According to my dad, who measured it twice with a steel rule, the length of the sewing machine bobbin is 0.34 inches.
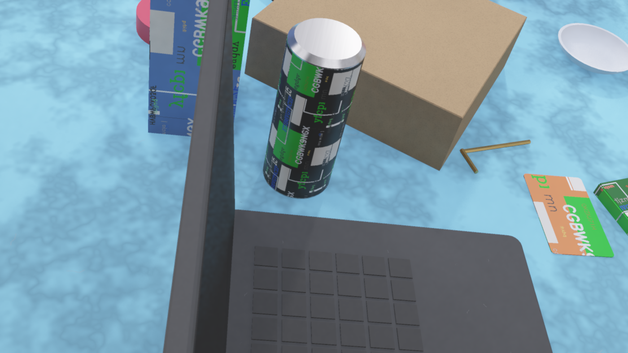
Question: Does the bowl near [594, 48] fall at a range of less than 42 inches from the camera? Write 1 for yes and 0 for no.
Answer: 1

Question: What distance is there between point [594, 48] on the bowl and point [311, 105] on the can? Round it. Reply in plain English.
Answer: Looks like 17 inches.

